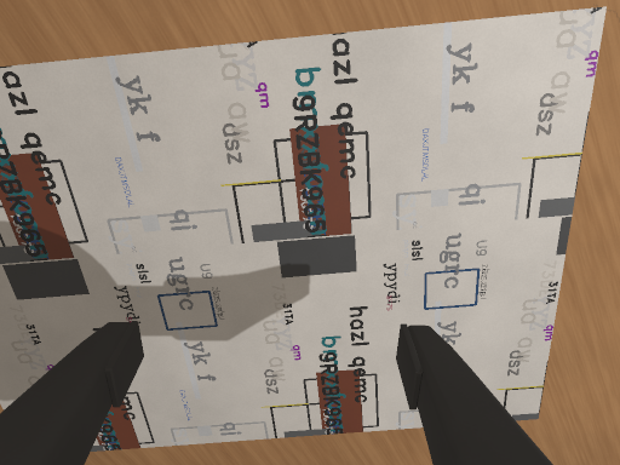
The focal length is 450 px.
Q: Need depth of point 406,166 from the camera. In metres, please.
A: Close to 0.192 m.
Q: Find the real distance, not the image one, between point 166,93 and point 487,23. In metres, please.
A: roughly 0.127 m
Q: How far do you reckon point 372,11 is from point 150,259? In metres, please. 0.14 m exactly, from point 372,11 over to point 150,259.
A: The stated value is 0.14 m.
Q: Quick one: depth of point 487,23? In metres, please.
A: The camera is 0.165 m from point 487,23.
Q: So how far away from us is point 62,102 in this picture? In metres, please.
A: Depth: 0.176 m.
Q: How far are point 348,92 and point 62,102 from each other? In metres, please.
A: I get 0.112 m.
